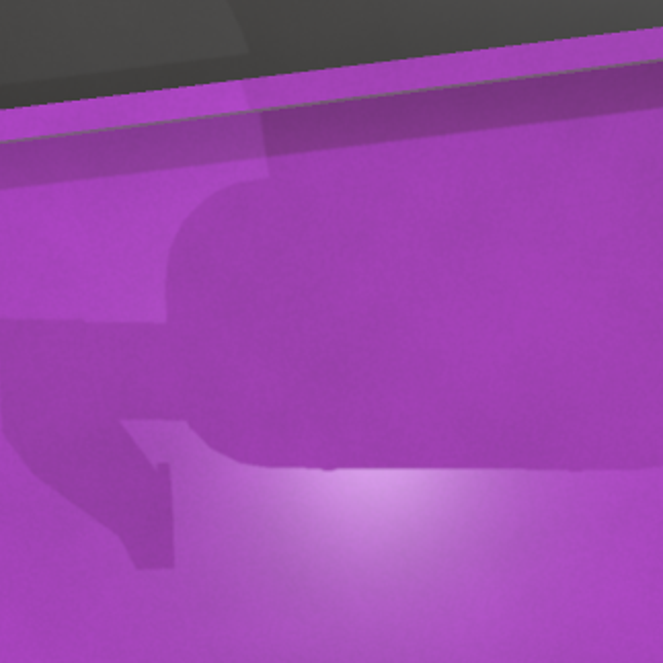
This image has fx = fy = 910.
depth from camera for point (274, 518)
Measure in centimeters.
15
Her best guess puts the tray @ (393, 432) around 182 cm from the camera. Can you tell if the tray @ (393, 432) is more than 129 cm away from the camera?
Nope.
